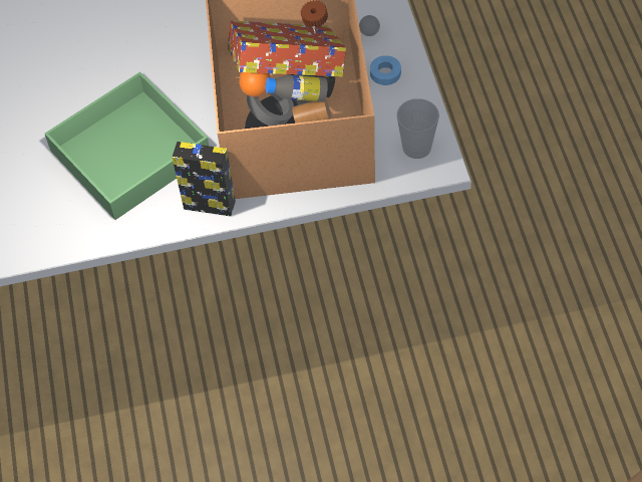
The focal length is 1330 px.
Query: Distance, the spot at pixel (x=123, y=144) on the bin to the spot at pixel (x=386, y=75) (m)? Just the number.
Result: 0.58
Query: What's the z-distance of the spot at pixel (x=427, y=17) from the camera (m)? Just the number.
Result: 3.81
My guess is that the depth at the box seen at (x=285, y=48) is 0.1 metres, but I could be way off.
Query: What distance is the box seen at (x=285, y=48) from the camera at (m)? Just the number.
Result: 2.63
